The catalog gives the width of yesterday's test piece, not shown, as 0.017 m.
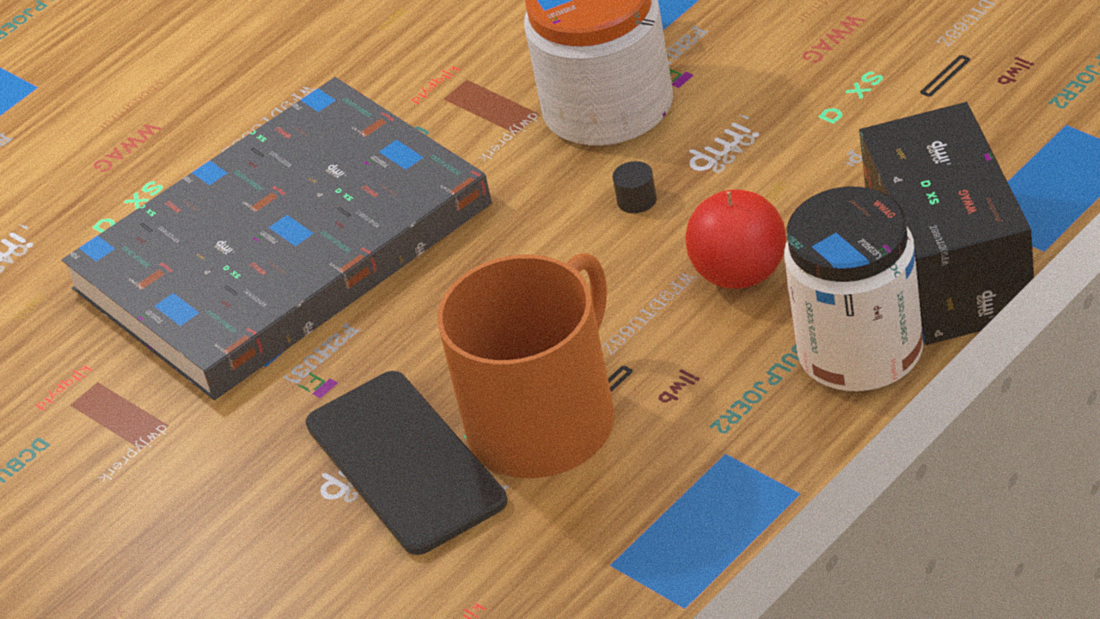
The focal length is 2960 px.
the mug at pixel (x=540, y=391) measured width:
0.1 m
